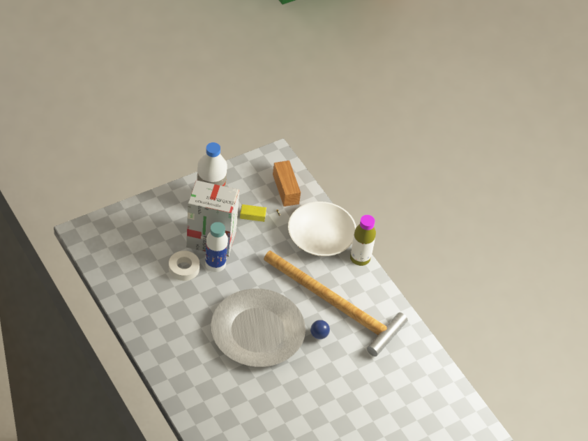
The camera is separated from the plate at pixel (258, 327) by 2.78 meters.
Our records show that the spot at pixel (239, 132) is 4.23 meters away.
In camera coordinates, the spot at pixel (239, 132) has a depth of 4.23 meters.
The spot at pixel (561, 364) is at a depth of 3.79 meters.
